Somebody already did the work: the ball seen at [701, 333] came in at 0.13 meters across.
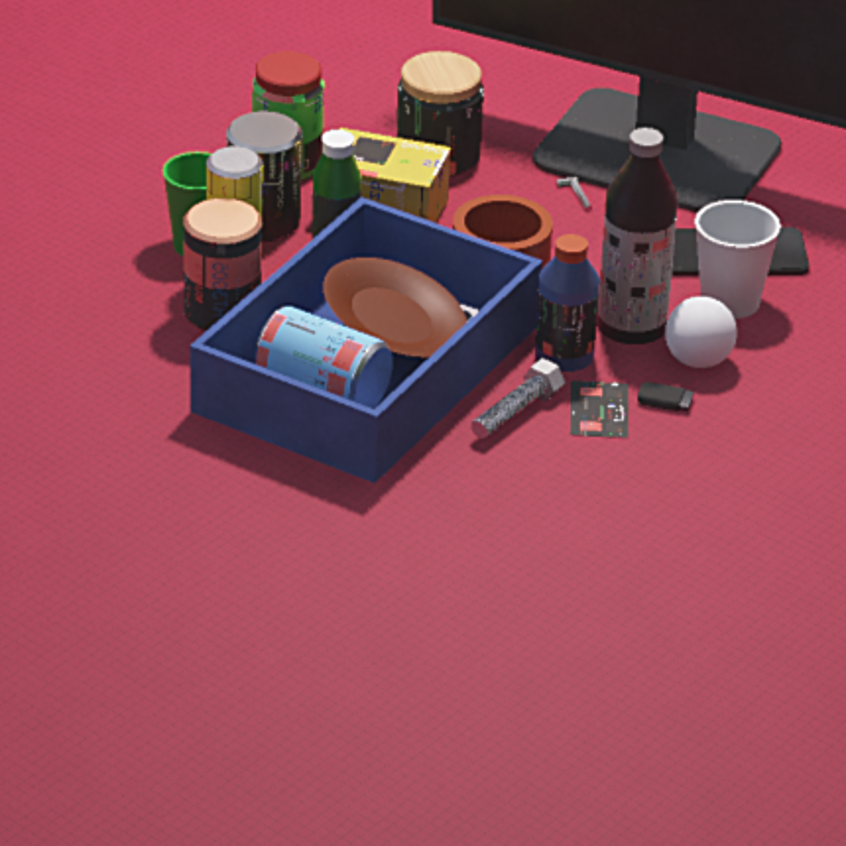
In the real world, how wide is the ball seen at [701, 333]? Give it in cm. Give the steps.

Real size = 13.0 cm (as stated)
Answer: 13.0 cm
